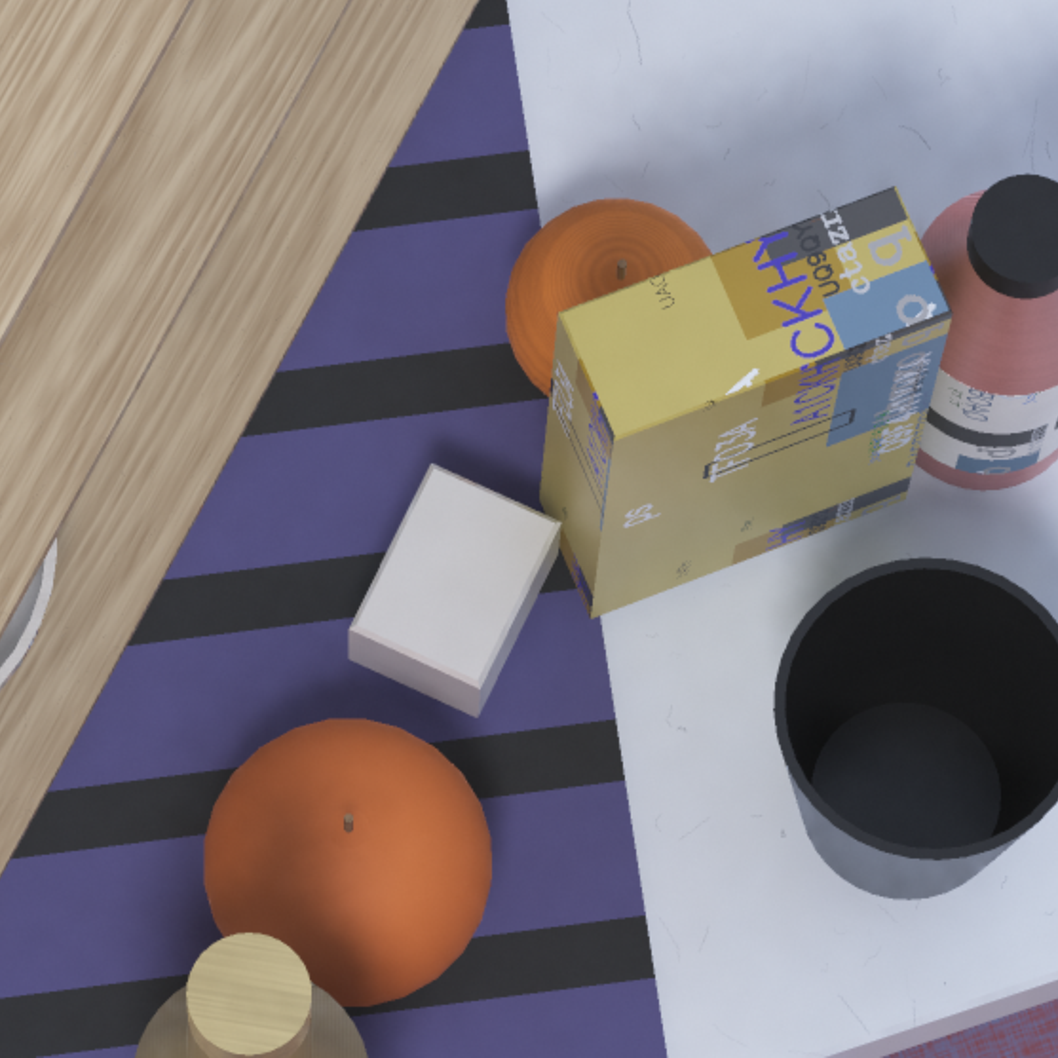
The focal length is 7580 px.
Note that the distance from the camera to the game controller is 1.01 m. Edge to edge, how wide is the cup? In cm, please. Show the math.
Distance from the camera ~ 198.5 cm
Edges: (802, 817), (1047, 610)
Span in pixels = sqrt((1047 - 802)**2 + (817 - 610)**2) = 321 px
Actual span = distance from the camera * span in pixels / focal length = 198.5 * 321 / 7580 = 8.4 cm
